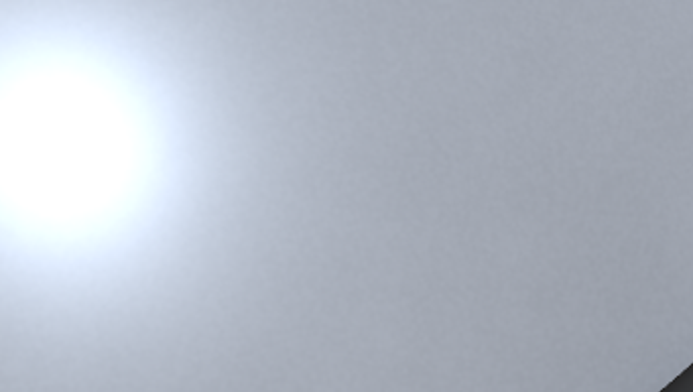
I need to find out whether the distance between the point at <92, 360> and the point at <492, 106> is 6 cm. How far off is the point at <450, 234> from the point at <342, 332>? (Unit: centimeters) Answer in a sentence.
The Euclidean distance from the point at <342, 332> to the point at <450, 234> measures 1.6 cm.

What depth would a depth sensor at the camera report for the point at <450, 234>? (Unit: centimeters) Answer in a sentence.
The z-distance from the camera to the point at <450, 234> is 16.4 cm.

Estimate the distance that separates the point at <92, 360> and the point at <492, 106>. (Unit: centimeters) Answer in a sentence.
From the point at <92, 360> to the point at <492, 106> it is 5.1 cm.

